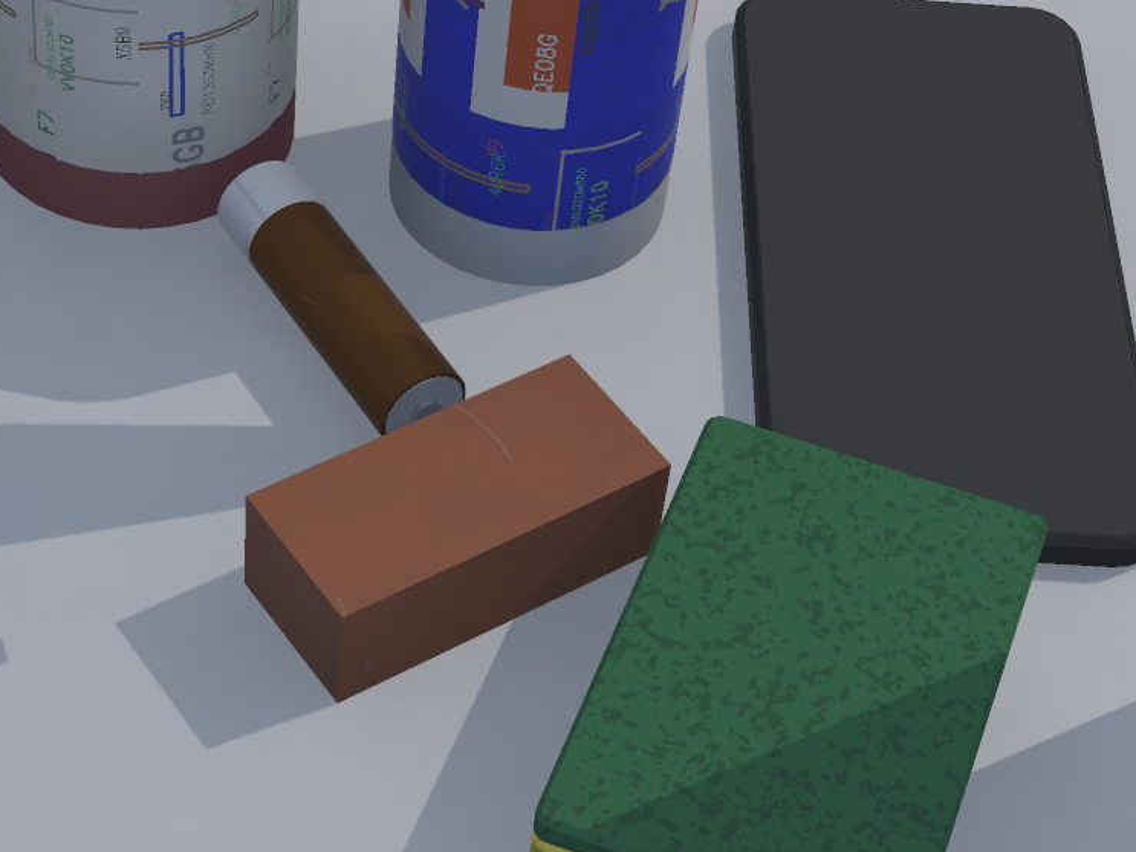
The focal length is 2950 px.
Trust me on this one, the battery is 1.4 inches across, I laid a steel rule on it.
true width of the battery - 1.4 inches
